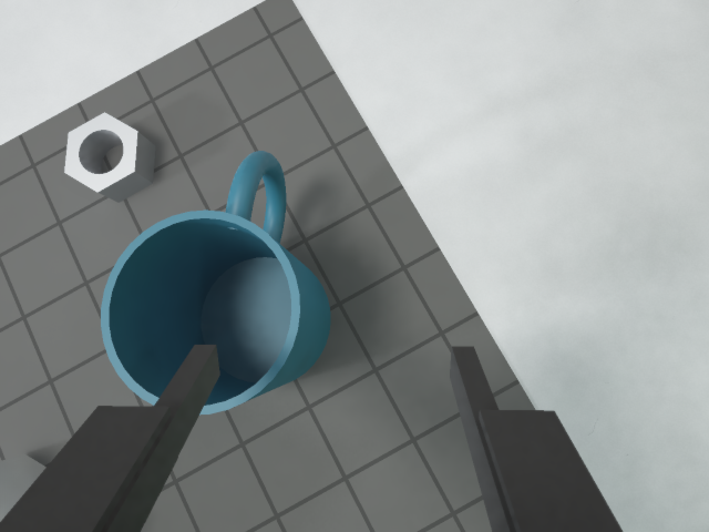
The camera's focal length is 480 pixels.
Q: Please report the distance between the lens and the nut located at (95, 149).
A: ~27 centimetres
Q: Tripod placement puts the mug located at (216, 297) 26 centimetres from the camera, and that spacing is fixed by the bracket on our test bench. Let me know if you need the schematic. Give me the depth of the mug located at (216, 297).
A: 26 centimetres
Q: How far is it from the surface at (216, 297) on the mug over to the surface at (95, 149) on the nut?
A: ~11 centimetres
